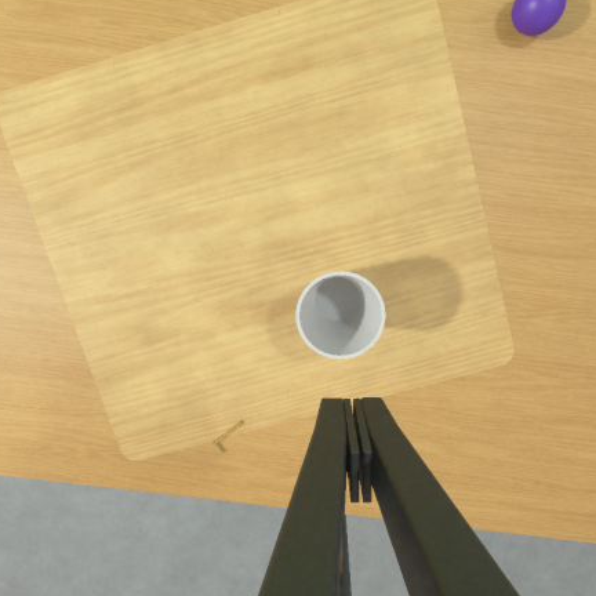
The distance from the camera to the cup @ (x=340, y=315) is 15 inches.
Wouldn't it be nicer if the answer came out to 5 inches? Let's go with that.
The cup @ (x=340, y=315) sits 15 inches from the camera.
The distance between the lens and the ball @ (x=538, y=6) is 12 inches.
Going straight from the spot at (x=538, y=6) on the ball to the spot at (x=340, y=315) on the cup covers 13 inches.
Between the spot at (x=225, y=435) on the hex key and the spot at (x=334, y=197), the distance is 11 inches.
